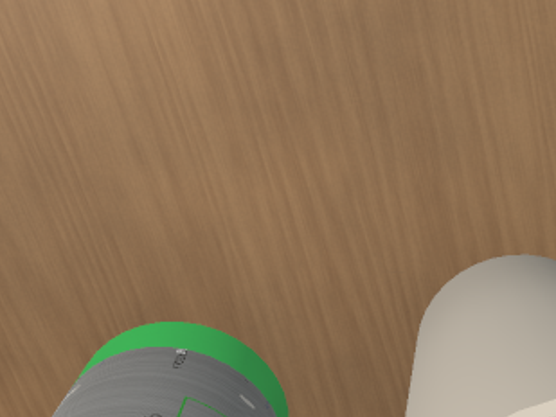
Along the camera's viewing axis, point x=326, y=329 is 21.7 cm out.
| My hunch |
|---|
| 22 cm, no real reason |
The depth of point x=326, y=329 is 21.7 cm.
